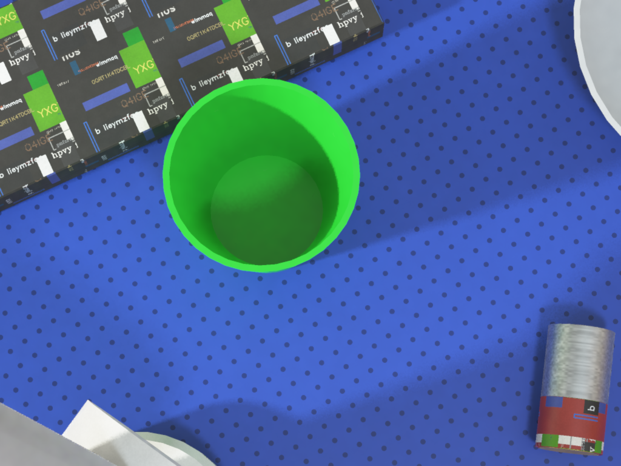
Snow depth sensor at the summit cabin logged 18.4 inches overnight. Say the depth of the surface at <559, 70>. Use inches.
36.5
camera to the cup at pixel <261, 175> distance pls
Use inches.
36
